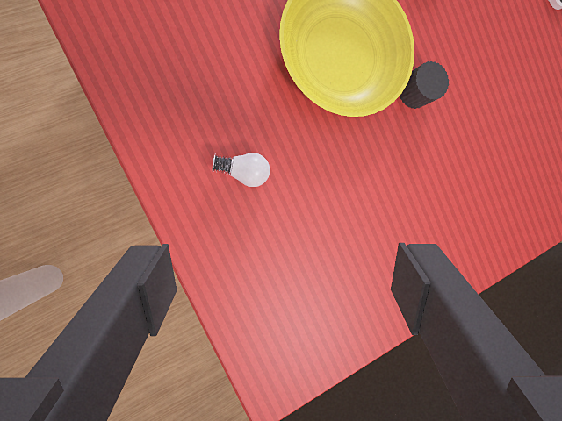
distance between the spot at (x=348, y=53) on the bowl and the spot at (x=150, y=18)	0.155 m
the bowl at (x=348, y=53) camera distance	0.267 m
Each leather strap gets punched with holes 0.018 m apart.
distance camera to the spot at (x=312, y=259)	0.264 m
